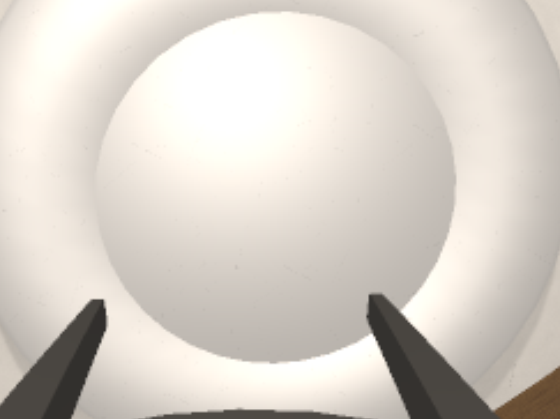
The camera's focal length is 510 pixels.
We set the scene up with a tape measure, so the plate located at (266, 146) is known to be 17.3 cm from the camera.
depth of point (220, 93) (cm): 16.6
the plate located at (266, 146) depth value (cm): 17.3
